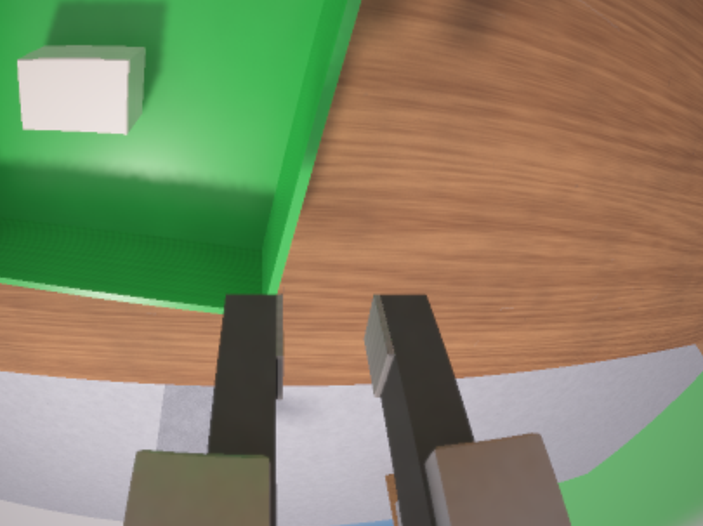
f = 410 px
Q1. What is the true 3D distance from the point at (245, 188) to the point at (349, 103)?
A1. 5.6 cm

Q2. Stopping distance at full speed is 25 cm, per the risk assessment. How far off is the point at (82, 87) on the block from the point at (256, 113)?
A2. 6.5 cm

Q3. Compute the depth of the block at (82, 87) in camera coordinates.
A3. 10.6 cm

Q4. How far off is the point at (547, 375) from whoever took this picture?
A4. 226.2 cm

